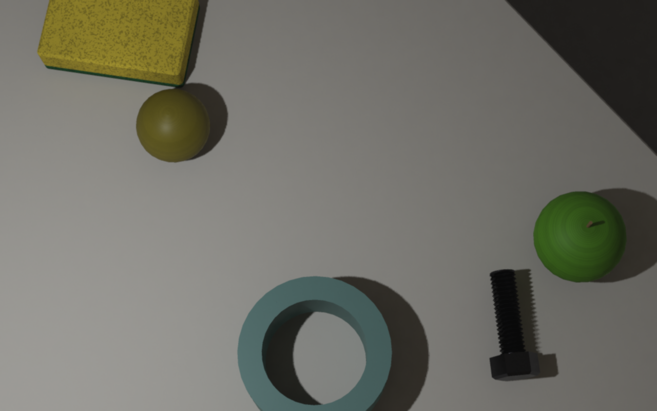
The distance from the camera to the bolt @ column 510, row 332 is 90 centimetres.
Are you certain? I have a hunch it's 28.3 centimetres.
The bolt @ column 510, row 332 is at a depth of 90 centimetres.
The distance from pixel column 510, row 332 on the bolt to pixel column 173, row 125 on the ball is 29.5 centimetres.
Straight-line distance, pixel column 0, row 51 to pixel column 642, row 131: 102.7 centimetres.
